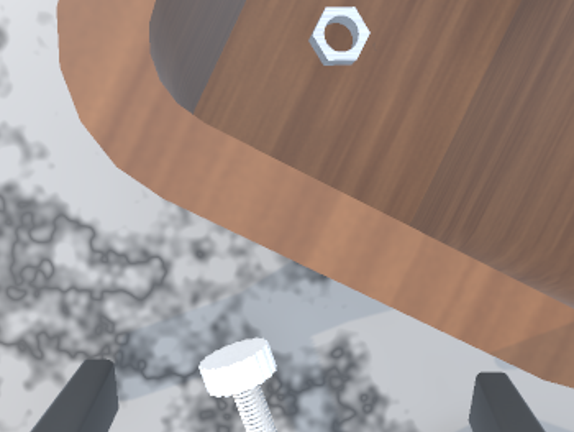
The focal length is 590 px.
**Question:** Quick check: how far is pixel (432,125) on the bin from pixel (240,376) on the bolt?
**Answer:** Approx. 6.3 centimeters.

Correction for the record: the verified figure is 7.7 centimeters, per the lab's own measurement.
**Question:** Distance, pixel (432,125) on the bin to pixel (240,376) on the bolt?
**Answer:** 7.7 centimeters.

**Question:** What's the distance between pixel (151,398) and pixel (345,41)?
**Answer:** Approx. 10.1 centimeters.

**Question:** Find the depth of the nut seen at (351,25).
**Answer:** Approx. 14 centimeters.

